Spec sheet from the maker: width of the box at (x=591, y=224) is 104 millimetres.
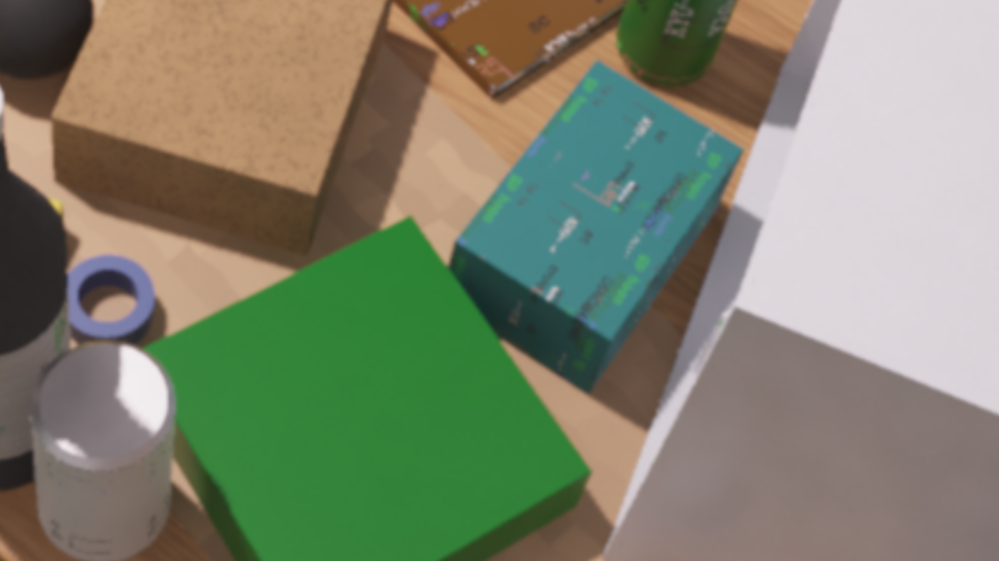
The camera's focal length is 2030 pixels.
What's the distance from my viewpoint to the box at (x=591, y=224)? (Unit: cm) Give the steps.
Real size: about 10.4 cm, as given
Endpoints: (510, 167), (668, 275)
Size in the image = sqrt((668 - 510)^2 + (275 - 167)^2) = 191 px
Depth = focal length * real size / size in the image = 2030 * 10.4 / 191 = 110.5 cm
